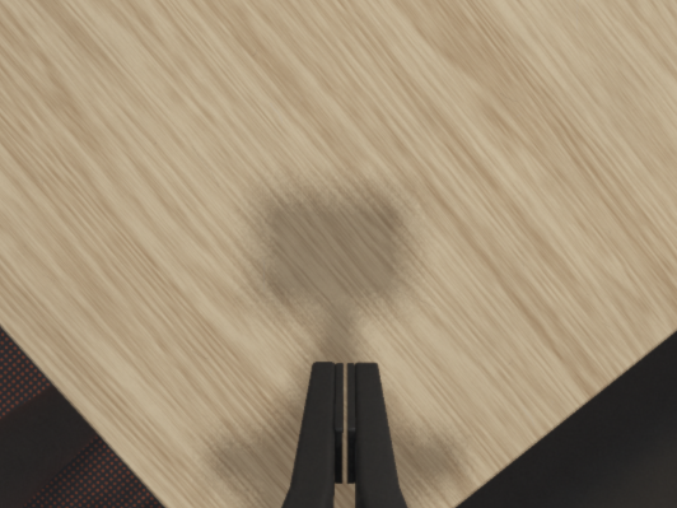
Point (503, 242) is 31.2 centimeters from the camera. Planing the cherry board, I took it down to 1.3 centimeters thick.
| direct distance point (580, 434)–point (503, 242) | 14.7 centimeters |
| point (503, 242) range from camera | 31.2 centimeters |
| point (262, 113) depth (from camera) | 30.6 centimeters |
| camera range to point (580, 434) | 36.9 centimeters |
